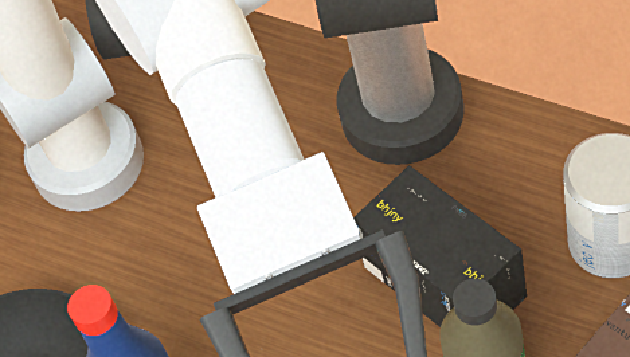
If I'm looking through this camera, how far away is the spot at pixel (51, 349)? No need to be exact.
4 ft.
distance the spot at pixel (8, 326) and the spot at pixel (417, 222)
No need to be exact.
1 ft.
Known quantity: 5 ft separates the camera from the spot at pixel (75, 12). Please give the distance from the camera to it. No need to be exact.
5 ft.
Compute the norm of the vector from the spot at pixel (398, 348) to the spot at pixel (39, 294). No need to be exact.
1 ft.
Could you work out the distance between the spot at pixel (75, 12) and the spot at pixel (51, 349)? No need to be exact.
1 ft.
